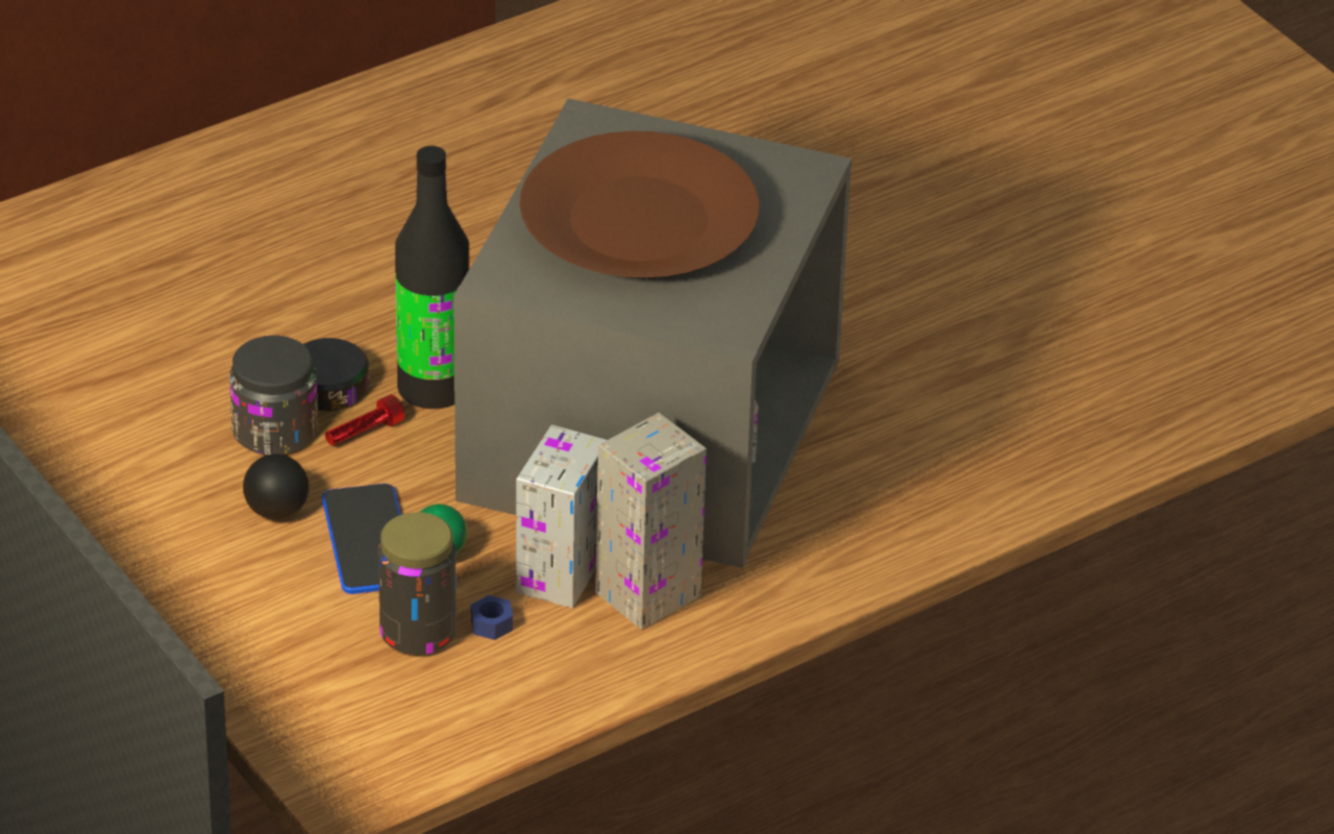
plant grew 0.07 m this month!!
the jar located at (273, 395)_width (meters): 0.09
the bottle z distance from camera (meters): 4.71
